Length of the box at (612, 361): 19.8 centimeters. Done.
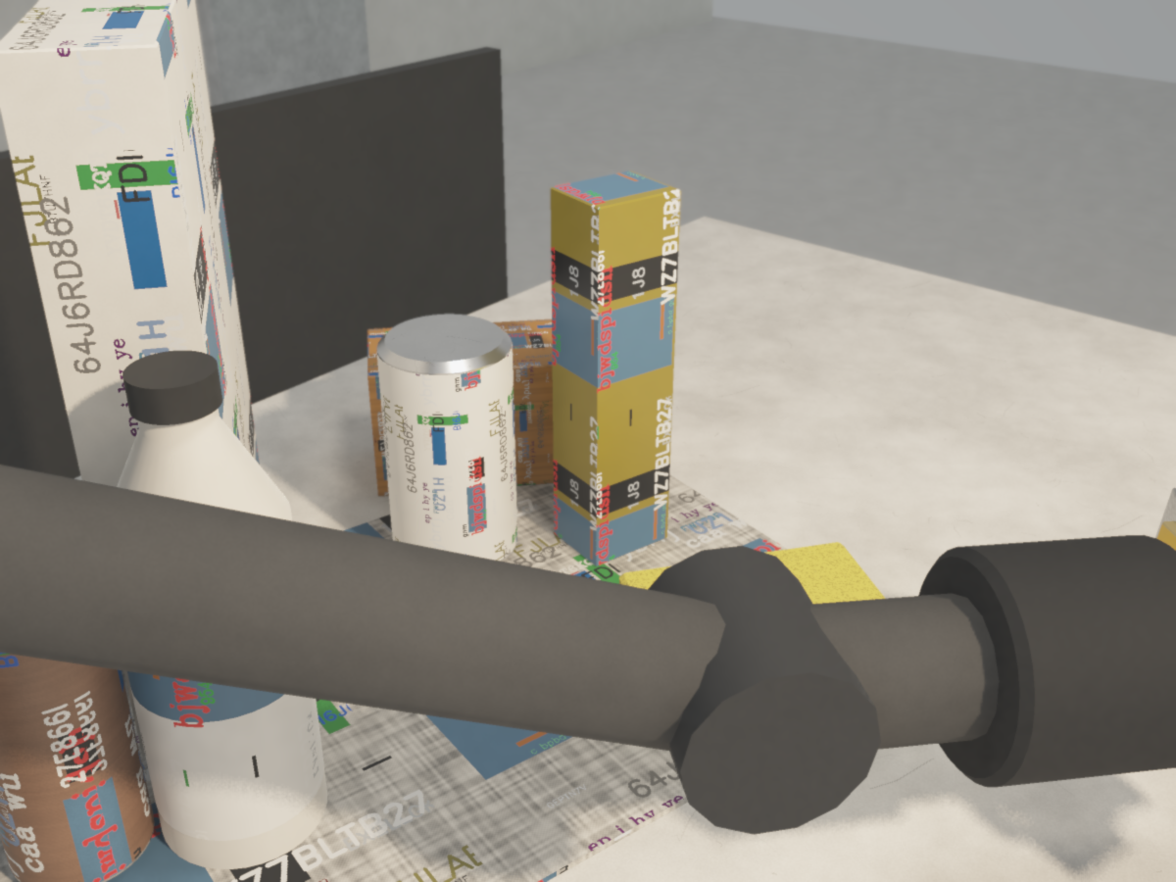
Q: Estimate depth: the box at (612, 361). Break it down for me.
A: Actual span = 19.8 cm, as given
Opposite edges: (615, 174), (619, 556)
Apparent span = sqrt((619 - 615)**2 + (556 - 174)**2) = 382 px
Focal length ~ 1250 px
Distance = focal length * actual span / apparent span = 1250 * 19.8 / 382 = 64.8 cm
